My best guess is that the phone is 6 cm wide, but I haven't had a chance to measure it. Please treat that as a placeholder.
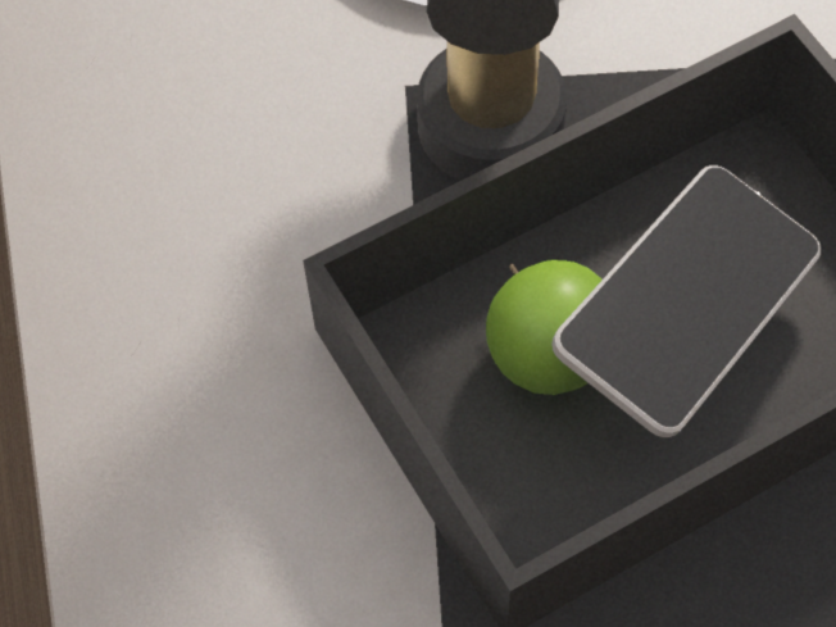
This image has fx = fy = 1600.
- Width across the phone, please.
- Something like 7.5 cm.
